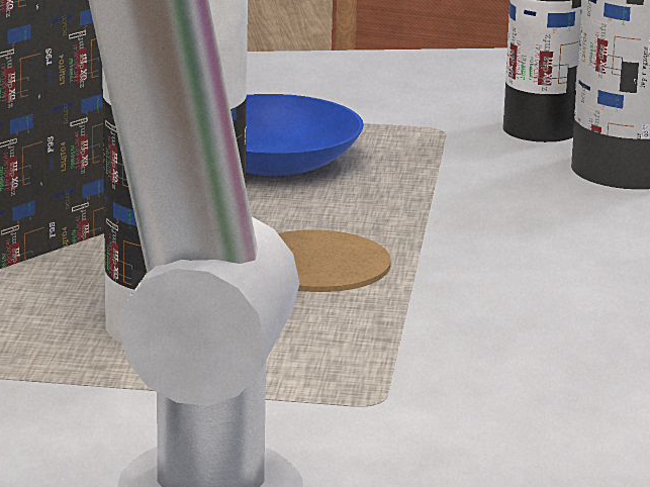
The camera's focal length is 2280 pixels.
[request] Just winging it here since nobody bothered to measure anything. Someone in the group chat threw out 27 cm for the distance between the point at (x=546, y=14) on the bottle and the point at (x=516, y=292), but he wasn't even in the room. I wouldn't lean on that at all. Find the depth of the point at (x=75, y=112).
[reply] 154.3 cm
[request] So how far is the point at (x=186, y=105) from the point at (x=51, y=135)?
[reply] 45.3 cm
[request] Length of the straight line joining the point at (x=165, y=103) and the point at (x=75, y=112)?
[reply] 46 cm
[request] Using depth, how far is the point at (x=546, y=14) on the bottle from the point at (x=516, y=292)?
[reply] 32.2 cm
